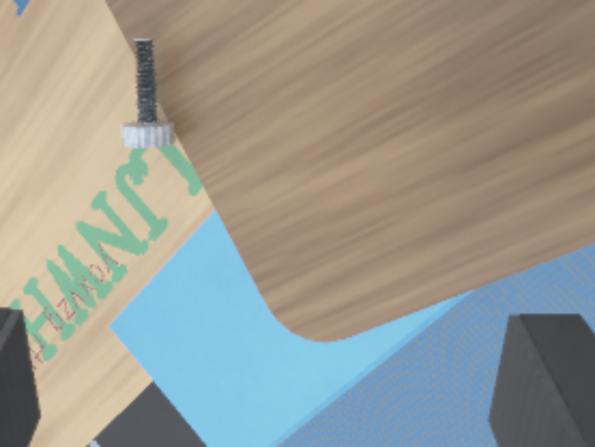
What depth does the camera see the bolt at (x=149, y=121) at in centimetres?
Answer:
around 18 centimetres
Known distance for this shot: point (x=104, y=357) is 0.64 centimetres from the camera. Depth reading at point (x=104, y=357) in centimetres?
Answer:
Roughly 22.2 centimetres. The 0.64 centimetres figure must have the wrong number or unit.
